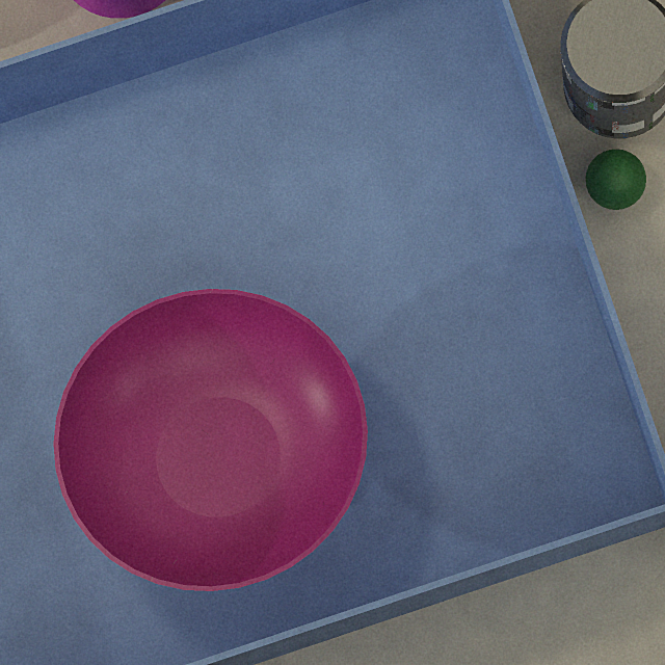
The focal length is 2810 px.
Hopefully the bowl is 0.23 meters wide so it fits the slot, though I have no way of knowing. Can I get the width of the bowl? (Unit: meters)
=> about 0.19 meters
